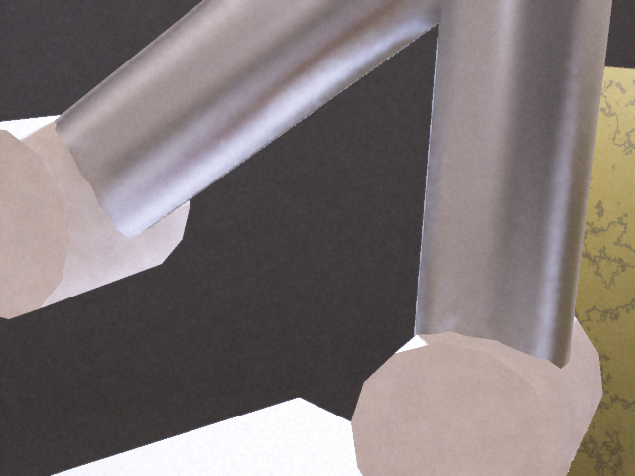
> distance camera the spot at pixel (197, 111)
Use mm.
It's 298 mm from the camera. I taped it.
298 mm
